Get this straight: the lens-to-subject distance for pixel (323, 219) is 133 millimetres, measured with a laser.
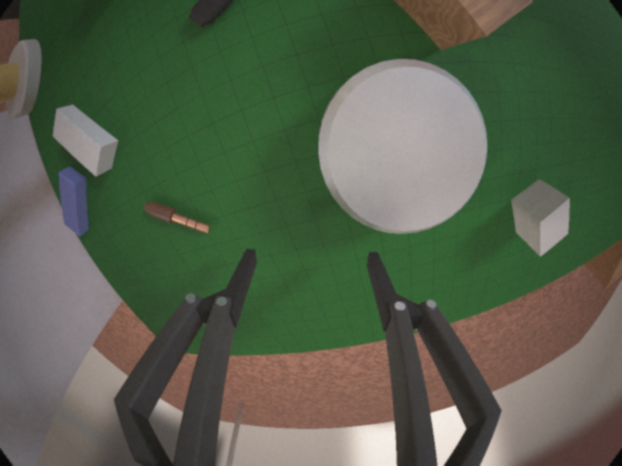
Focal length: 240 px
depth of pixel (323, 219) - 133 millimetres
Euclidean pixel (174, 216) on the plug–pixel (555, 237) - 247 millimetres
